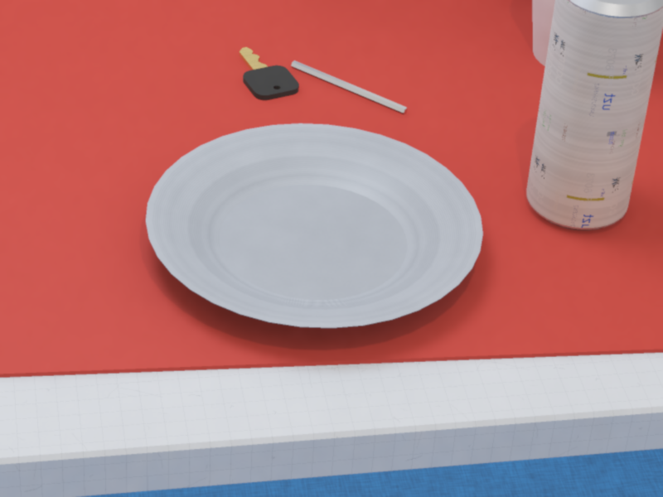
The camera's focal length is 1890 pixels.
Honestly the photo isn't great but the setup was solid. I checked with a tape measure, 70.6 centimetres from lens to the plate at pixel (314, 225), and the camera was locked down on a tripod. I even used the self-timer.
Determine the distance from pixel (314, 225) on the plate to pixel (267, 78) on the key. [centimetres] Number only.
10.2
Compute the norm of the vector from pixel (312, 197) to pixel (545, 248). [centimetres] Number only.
9
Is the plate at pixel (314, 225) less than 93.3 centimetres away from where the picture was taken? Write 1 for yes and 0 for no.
1
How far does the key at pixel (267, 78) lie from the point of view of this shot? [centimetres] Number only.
78.4
